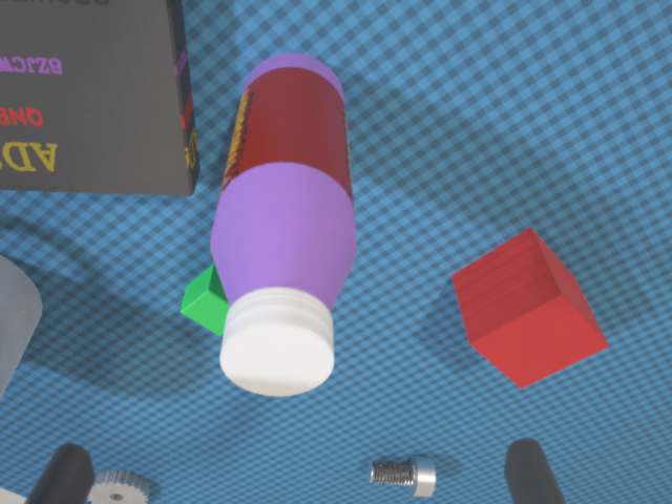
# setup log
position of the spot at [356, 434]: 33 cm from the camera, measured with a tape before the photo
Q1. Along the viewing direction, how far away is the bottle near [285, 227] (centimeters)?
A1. The distance between the lens and the bottle near [285, 227] is 12.2 cm.

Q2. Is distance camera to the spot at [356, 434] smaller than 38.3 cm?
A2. yes

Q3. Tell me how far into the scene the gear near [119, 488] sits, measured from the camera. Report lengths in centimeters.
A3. Measured from the camera, the gear near [119, 488] is 34.7 cm away.

